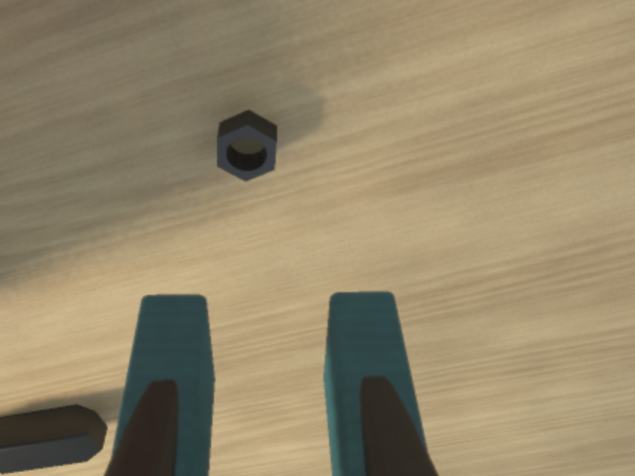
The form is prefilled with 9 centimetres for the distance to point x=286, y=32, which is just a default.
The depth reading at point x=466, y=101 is 14 centimetres.
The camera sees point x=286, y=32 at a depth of 13 centimetres.
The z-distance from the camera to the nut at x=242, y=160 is 14 centimetres.
